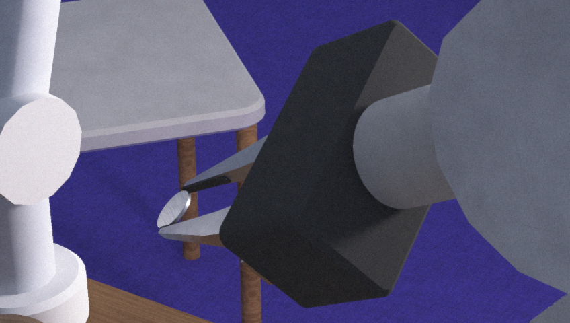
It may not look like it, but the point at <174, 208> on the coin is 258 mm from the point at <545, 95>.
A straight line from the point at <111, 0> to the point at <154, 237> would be 361 mm long.
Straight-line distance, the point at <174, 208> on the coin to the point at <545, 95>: 258 mm.
